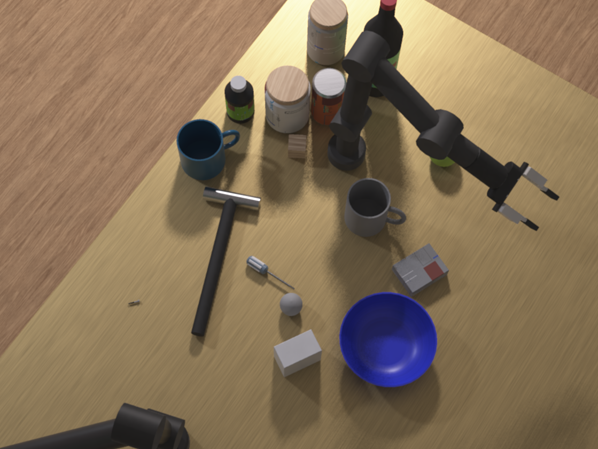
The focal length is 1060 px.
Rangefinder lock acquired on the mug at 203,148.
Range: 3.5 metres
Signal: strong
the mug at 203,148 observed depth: 3.5 metres
